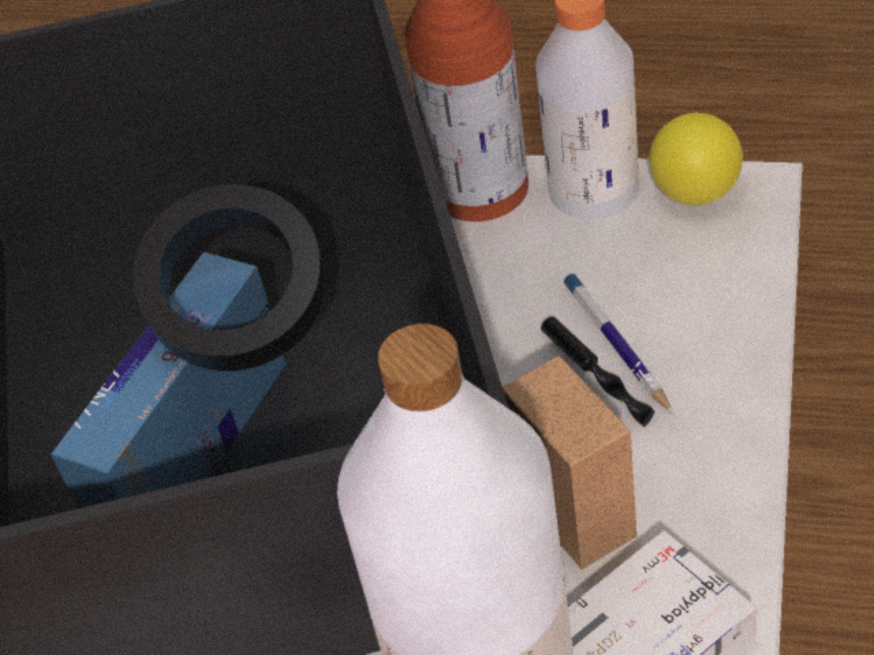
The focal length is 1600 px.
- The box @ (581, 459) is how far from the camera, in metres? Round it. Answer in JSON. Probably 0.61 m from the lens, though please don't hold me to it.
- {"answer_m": 0.82}
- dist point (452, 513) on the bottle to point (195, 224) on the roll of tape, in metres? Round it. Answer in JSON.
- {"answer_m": 0.36}
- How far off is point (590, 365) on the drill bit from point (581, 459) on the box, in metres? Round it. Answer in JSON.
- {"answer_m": 0.16}
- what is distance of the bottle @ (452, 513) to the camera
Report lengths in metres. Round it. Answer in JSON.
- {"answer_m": 0.62}
